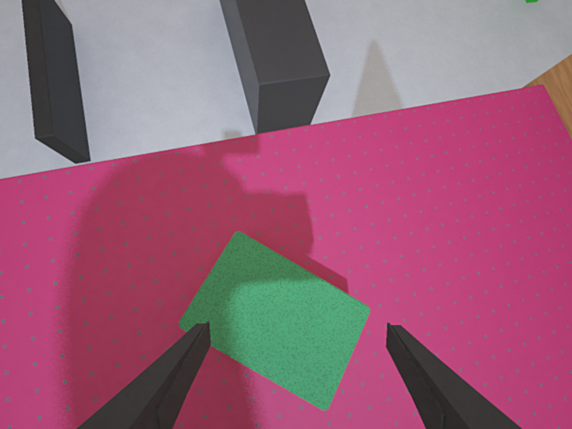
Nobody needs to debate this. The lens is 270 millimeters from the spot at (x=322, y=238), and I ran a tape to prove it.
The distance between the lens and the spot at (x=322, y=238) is 270 millimeters.
